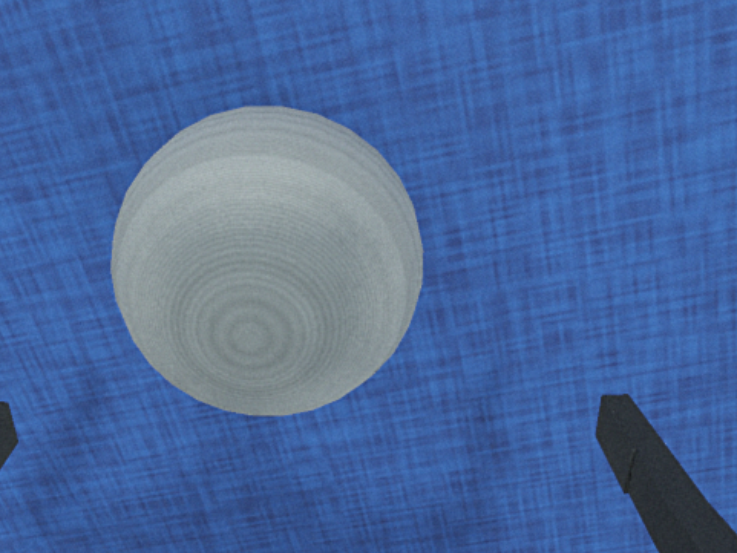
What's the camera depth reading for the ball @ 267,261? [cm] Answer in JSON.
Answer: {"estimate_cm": 12.3}
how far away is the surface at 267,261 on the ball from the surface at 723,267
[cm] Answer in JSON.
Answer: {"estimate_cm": 13.4}
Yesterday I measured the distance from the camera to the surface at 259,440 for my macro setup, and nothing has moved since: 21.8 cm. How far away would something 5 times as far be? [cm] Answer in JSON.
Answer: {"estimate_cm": 109}
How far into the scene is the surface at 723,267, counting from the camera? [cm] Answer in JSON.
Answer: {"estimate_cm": 19.5}
